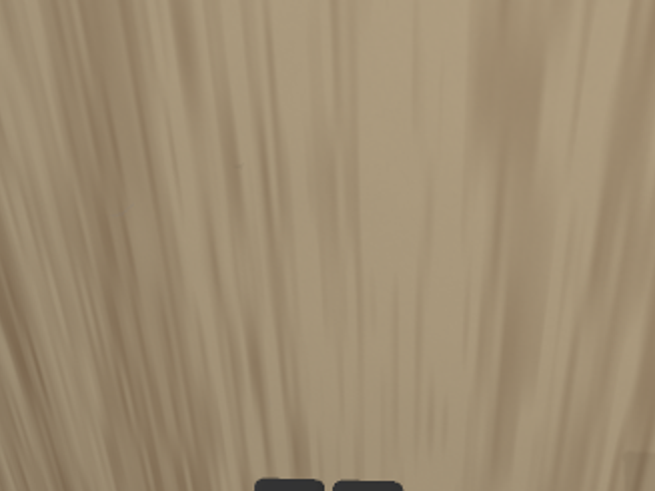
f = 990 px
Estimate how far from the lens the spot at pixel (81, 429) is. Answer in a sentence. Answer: Along the camera's viewing axis, the spot at pixel (81, 429) is 8.6 in out.
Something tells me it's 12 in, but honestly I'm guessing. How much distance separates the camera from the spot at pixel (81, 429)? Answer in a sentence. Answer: The range from the camera to the spot at pixel (81, 429) is 8.6 in.
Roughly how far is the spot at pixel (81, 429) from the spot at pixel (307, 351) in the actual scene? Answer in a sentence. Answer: Measured point to point, the spot at pixel (81, 429) and the spot at pixel (307, 351) are 2.8 in apart.
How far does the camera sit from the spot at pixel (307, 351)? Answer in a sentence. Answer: The depth at the spot at pixel (307, 351) is 6.8 in.
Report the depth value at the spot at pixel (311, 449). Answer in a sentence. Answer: The camera sees the spot at pixel (311, 449) at a depth of 7.4 in.
